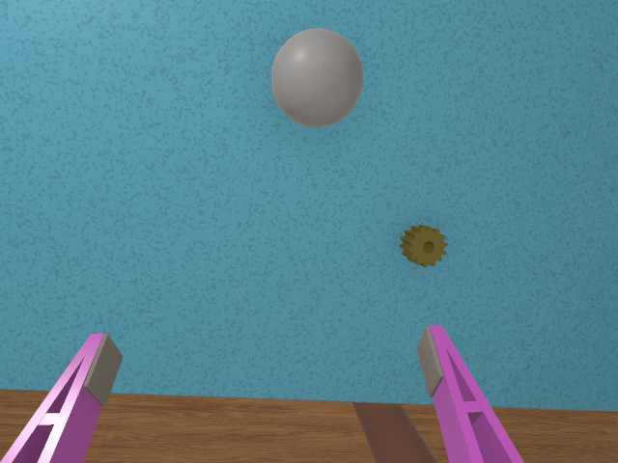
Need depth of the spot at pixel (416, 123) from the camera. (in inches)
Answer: 12.3 inches.
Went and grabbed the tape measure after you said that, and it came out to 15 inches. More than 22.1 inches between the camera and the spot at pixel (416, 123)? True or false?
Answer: False.
